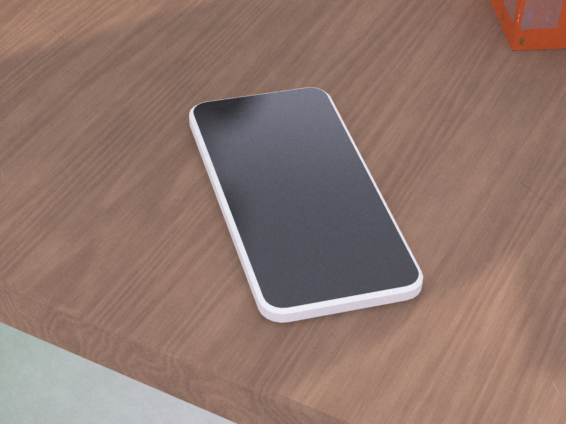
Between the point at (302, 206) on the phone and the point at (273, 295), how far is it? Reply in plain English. Estimated: 58 mm.
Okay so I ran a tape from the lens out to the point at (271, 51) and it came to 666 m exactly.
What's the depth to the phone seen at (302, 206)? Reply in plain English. Its depth is about 561 mm.
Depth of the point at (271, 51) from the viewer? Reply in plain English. I think there's been a mix-up: it looks like 666 mm, not 666 m.
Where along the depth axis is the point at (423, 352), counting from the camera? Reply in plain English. That's 509 mm.
